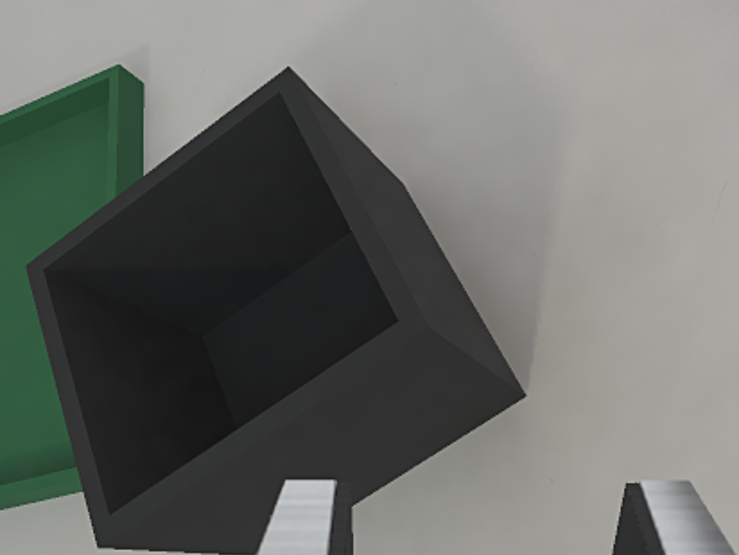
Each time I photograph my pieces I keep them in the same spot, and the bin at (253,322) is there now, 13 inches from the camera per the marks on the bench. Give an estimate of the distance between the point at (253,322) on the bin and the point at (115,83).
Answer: ~6 inches
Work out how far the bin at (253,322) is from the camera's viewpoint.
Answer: 13 inches
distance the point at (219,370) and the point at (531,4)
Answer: ~8 inches
